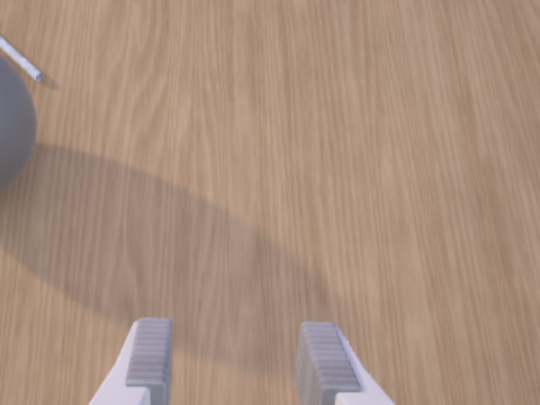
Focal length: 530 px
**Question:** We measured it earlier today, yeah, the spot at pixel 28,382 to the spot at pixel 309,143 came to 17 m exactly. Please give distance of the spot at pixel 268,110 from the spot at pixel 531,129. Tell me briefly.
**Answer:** Around 14.5 cm.

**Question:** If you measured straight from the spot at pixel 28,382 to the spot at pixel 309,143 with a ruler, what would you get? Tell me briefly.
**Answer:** It looks closer to 17 cm, so I'd double-check that 17 m.

